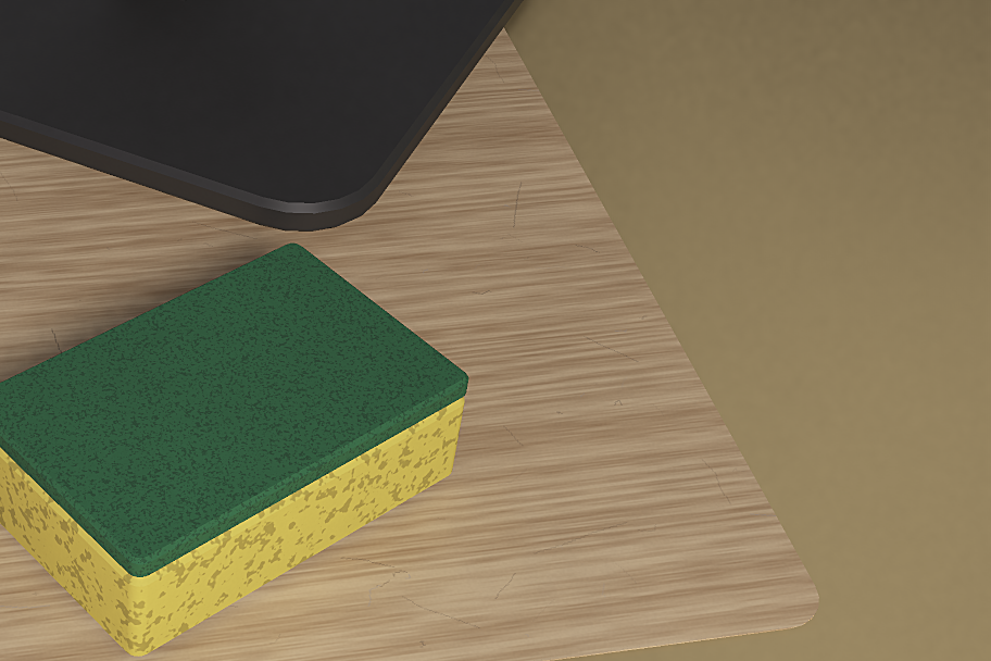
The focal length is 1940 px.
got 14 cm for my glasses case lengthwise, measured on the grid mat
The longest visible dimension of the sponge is 11 cm.
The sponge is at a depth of 44 cm.
